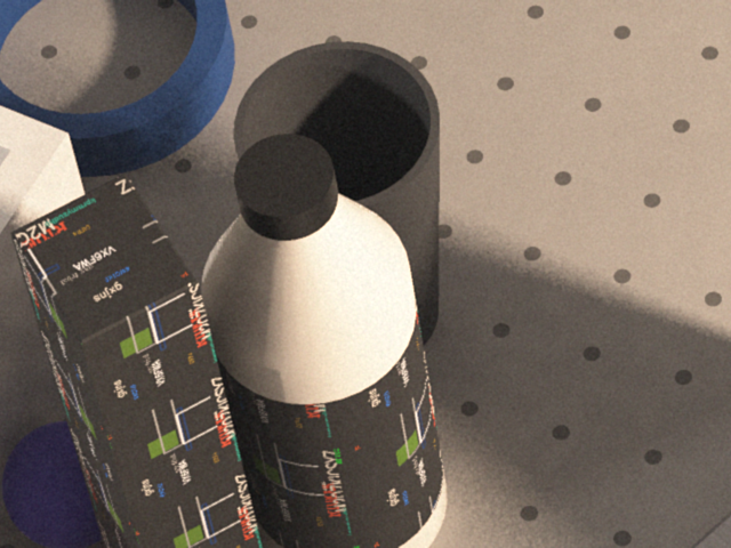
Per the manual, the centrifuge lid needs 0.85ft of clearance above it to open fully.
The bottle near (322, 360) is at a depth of 4ft.
